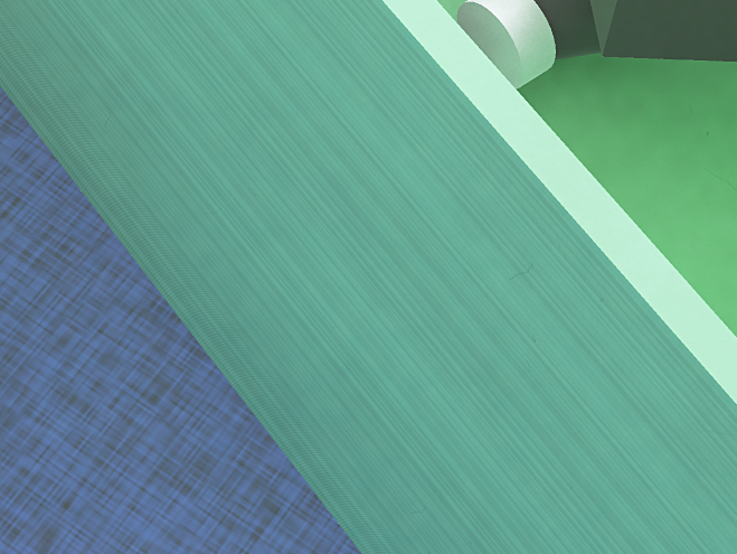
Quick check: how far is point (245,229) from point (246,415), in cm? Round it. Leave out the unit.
9
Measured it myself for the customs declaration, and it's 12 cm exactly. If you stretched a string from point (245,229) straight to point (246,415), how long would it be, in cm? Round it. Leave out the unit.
12
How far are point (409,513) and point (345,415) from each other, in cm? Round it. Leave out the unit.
4
